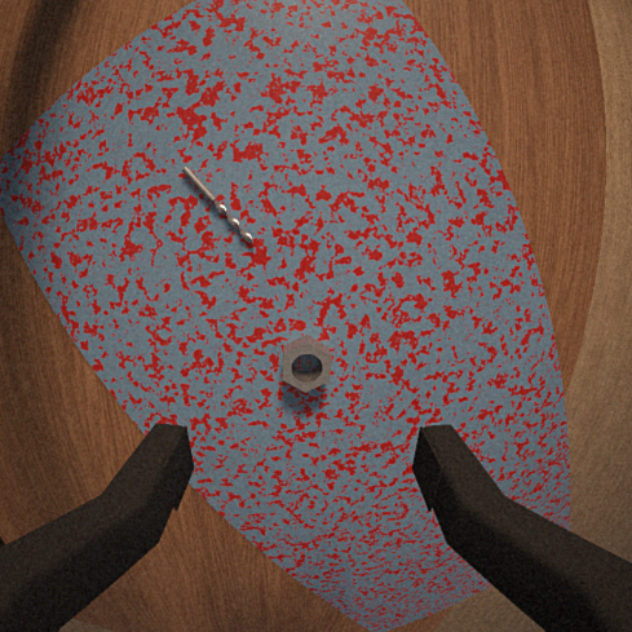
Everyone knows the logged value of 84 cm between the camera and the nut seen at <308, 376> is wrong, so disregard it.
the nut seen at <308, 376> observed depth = 19 cm.
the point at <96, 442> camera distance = 21 cm.
